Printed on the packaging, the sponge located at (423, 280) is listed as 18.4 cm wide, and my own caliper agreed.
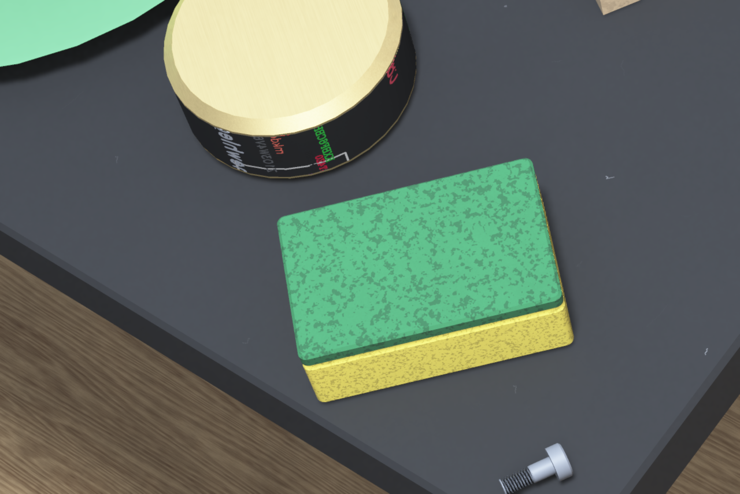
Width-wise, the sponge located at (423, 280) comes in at 18.4 cm.
